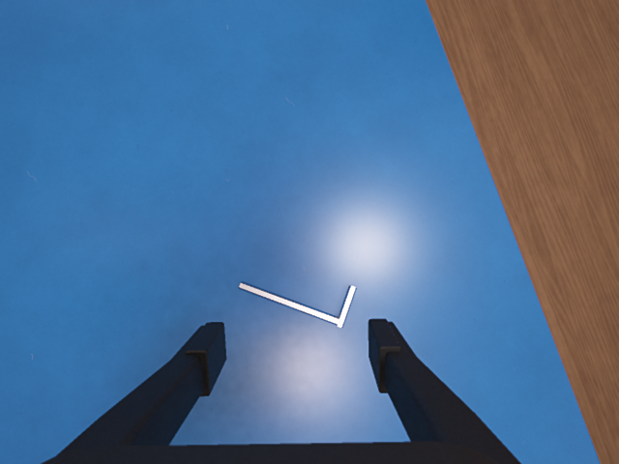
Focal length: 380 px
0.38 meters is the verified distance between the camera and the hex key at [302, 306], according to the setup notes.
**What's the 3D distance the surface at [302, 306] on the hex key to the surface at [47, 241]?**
about 0.27 meters

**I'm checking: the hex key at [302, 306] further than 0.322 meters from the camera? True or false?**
true

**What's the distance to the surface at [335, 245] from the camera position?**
about 0.396 meters

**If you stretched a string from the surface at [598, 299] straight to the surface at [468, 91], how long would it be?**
about 1.037 meters

